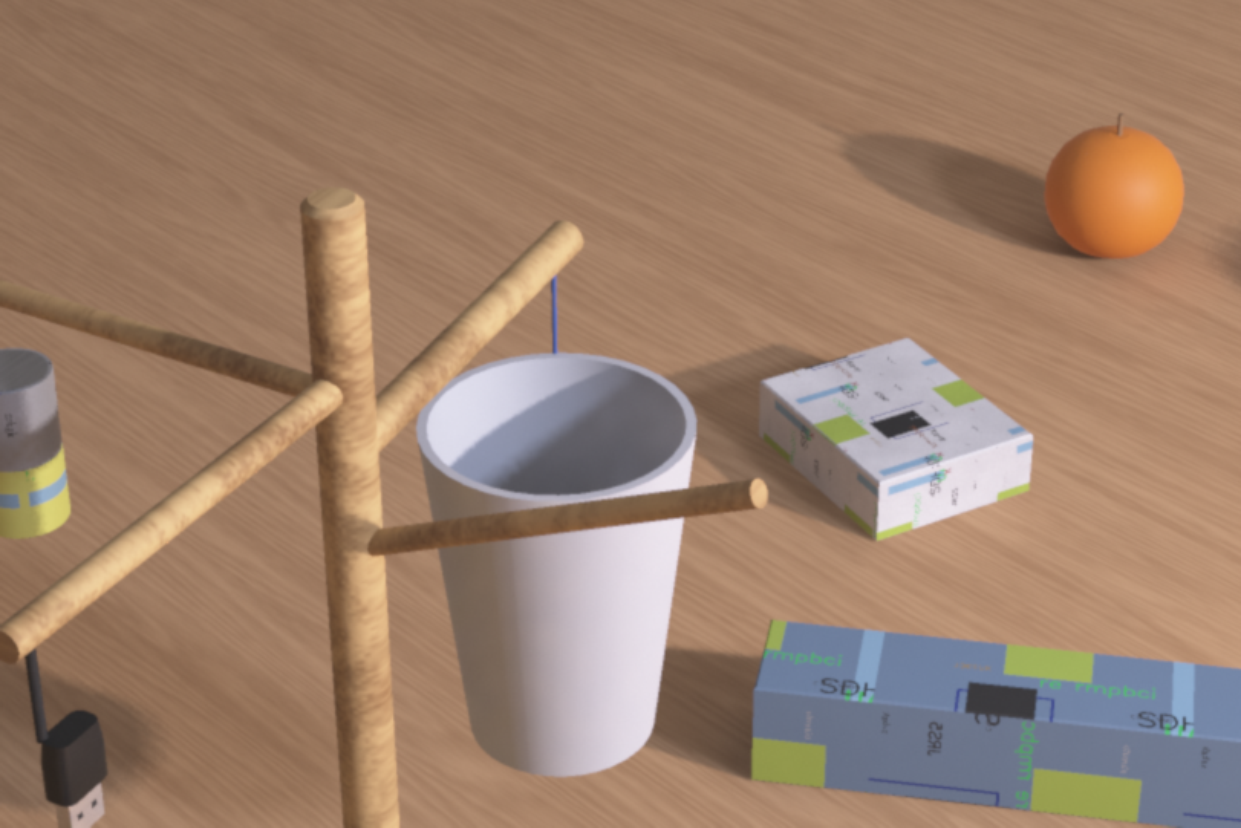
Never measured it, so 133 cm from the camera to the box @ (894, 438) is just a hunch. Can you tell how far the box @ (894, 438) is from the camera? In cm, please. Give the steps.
Actual size: about 8.5 cm
Endpoints: (795, 468), (997, 407)
Size in the image = sqrt((997 - 795)^2 + (468 - 407)^2) = 211 px
Focal length: about 2770 px
Distance from the camera = focal length * actual size / size in the image = 2770 * 8.5 / 211 = 111.6 cm
